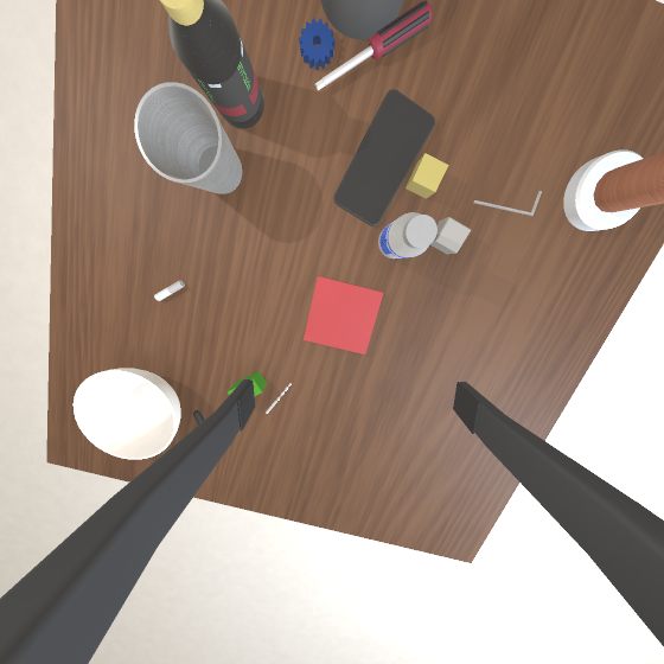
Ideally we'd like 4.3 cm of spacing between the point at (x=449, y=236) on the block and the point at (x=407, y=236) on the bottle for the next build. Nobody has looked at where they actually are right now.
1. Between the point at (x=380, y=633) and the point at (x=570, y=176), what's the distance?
248.7 cm
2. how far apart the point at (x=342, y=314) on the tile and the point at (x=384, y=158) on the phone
20.5 cm
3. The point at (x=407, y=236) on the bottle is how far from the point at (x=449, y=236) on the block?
10.7 cm
